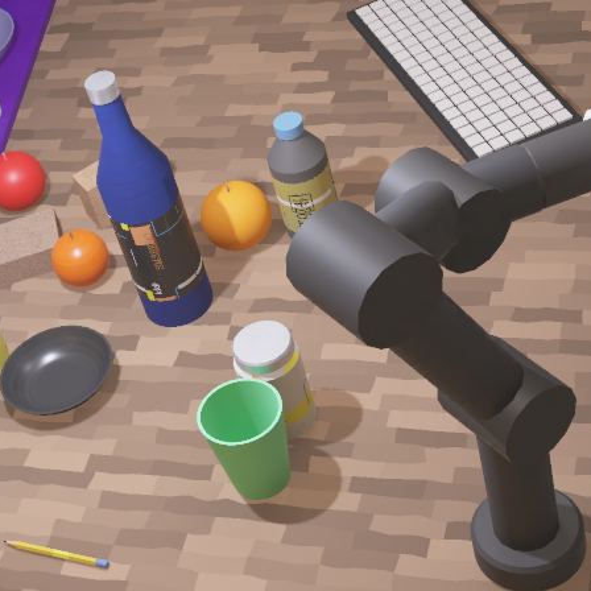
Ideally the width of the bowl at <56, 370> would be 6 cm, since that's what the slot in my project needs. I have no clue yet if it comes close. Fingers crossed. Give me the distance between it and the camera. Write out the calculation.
Actual size ≈ 12.1 cm
Opposite edges: (4, 396), (108, 344)
Apparent size = sqrt((108 - 4)^2 + (396 - 344)^2) = 116 px
Focal length ≈ 1530 px
Depth = focal length * actual size / apparent size = 1530 * 12.1 / 116 = 159.6 cm
